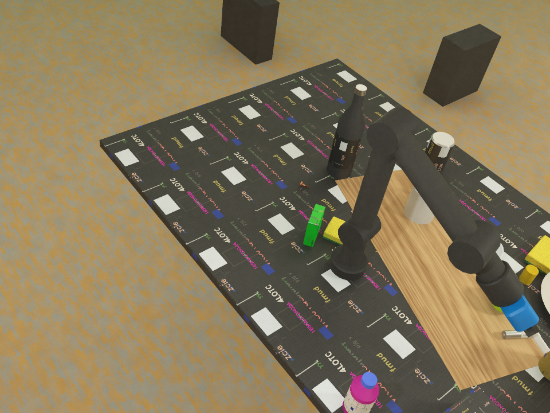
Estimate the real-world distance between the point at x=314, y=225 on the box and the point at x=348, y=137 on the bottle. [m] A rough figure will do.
0.3m
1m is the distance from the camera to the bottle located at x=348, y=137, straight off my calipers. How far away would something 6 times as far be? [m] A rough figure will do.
6m
